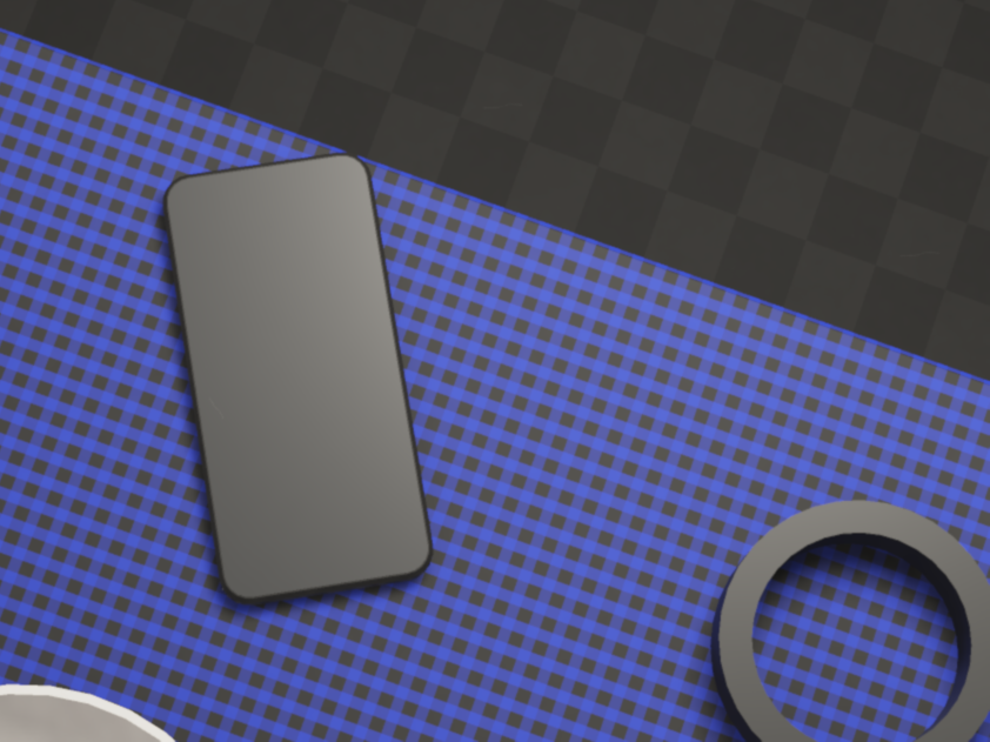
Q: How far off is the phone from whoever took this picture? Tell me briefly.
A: Looks like 115.2cm.
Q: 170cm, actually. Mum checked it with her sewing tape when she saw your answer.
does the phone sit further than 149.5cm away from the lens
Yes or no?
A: Yes.
